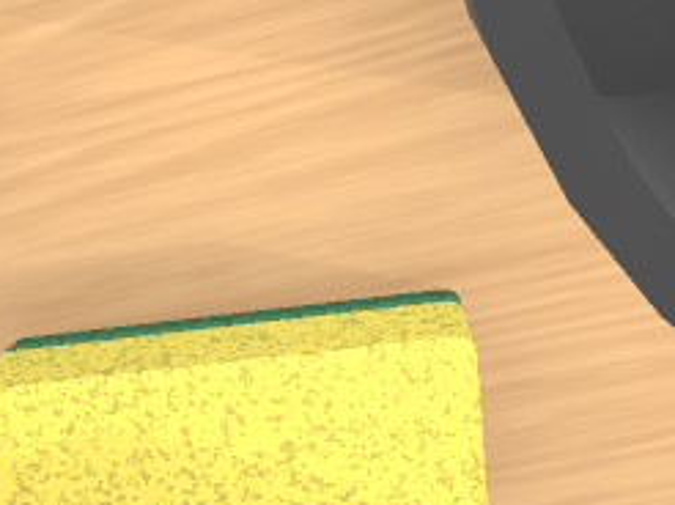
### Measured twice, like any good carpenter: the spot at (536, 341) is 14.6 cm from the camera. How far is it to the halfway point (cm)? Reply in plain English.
That comes to 7.3 cm.

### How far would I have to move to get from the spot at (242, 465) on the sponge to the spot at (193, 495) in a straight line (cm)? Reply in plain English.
In the real scene, the spot at (242, 465) on the sponge and the spot at (193, 495) are separated by 1.3 cm, point to point.

